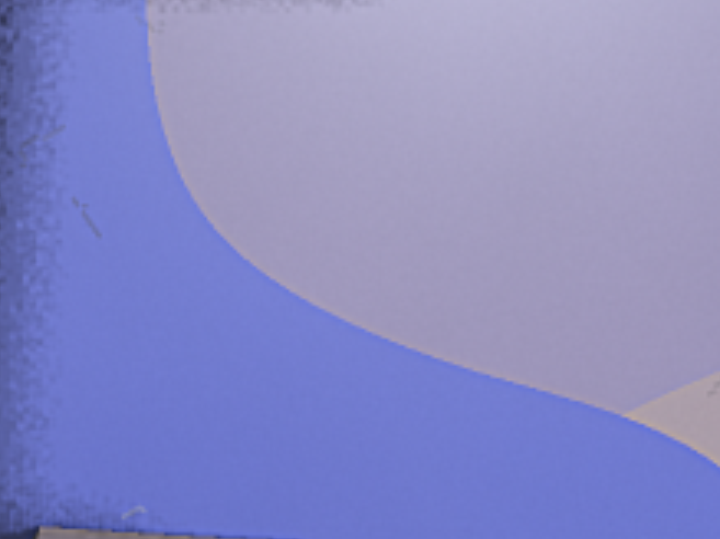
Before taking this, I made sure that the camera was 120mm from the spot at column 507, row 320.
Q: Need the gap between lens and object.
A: 120mm
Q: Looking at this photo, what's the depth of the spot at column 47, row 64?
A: approx. 111mm
